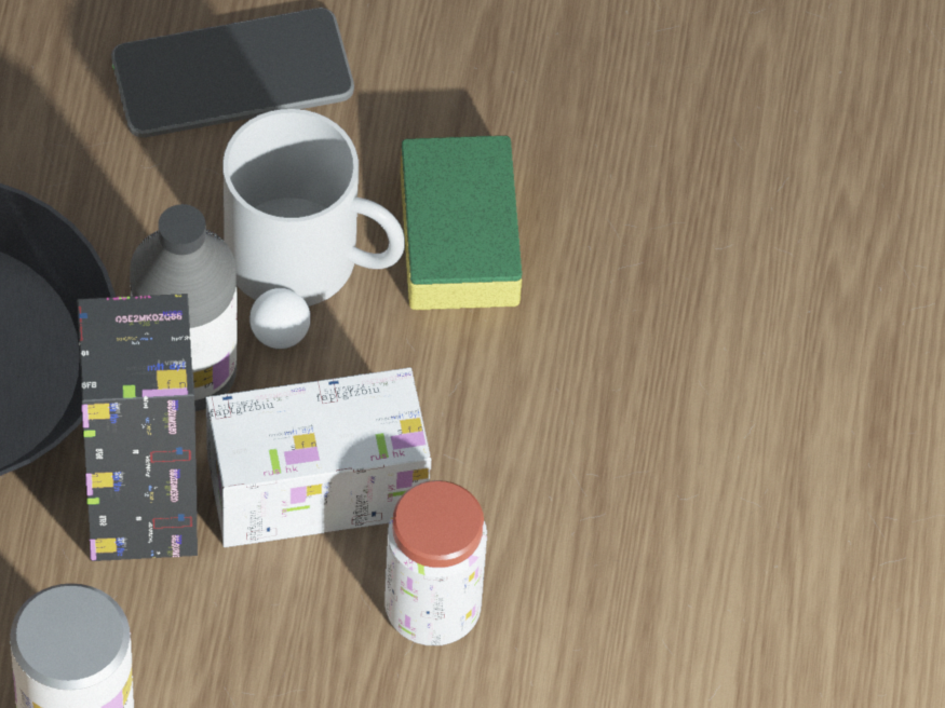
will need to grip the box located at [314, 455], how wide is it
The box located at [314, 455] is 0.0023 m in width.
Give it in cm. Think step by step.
0.0023 m can't be right, so I'll go by the picture.
Depth ≈ 316.1 cm
Opposite edges: (211, 472), (425, 441)
Span in the image = √((425 − 211)² + (472 − 441)²) = 216 px
Focal length ≈ 4960 px
Physical span = depth × span in the image / focal length = 316.1 × 216 / 4960 = 13.8 cm
